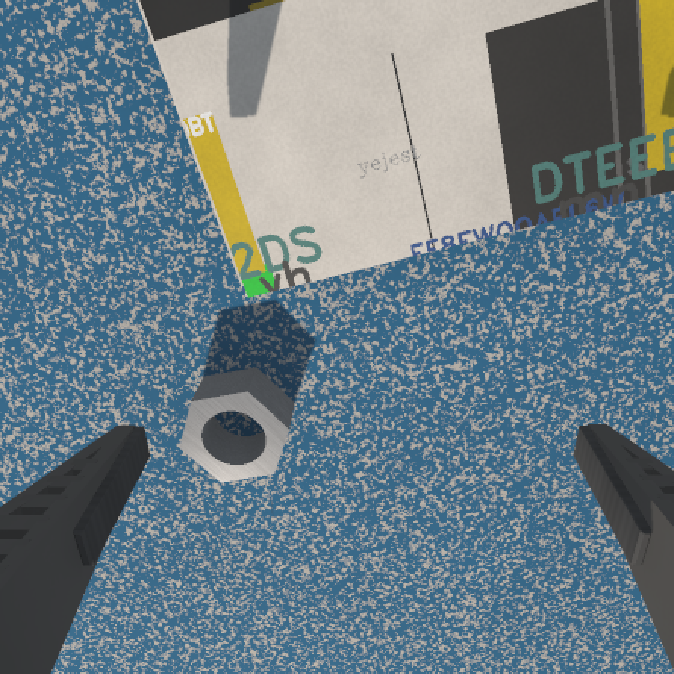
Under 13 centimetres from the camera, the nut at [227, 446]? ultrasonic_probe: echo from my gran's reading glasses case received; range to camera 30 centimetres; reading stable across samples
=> No
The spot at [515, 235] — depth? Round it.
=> Around 18 centimetres
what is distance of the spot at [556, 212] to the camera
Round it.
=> Around 15 centimetres
